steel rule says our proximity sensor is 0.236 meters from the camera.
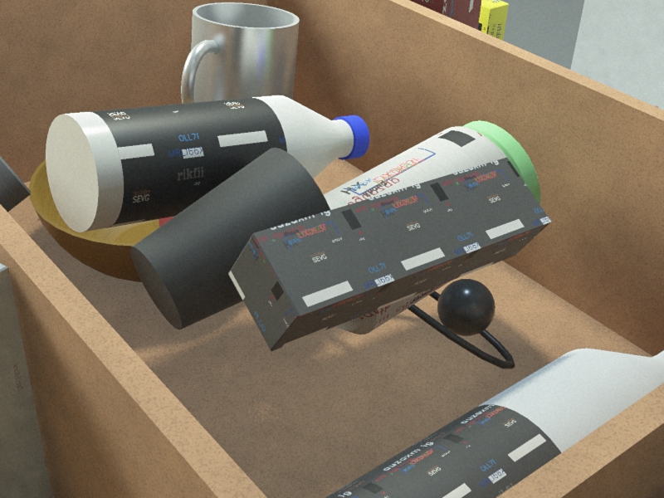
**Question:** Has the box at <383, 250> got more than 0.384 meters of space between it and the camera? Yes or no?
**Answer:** Yes

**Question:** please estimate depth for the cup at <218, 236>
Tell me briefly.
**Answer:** 0.48 meters, roughly.

